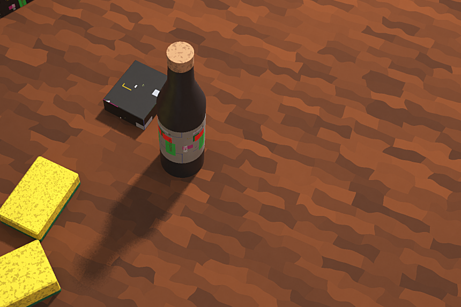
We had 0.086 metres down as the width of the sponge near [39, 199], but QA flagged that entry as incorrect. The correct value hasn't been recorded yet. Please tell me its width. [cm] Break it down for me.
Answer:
Depth ~ 87.3 cm
Endpoints: (18, 184), (60, 212)
Apparent size = sqrt((60 - 18)**2 + (212 - 184)**2) = 50 px
Focal length ~ 680 px
Physical size = depth * apparent size / focal length = 87.3 * 50 / 680 = 6.4 cm
